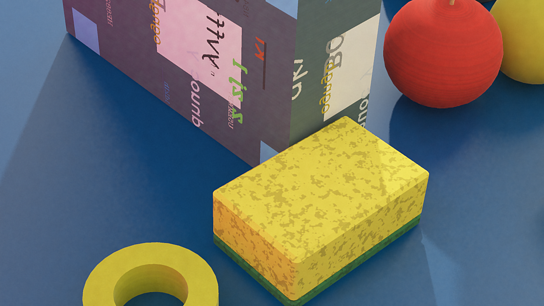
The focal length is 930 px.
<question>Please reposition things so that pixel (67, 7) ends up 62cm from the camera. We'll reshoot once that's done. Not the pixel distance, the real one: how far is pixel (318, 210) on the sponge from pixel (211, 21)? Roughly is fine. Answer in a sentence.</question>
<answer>The segment joining pixel (318, 210) on the sponge and pixel (211, 21) has a length of 11cm.</answer>
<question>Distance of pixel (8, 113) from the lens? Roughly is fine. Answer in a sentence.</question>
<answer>In camera coordinates, pixel (8, 113) has a depth of 51cm.</answer>
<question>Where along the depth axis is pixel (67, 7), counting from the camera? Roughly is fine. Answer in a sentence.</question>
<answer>Seen from the camera, pixel (67, 7) lies at a depth of 56cm.</answer>
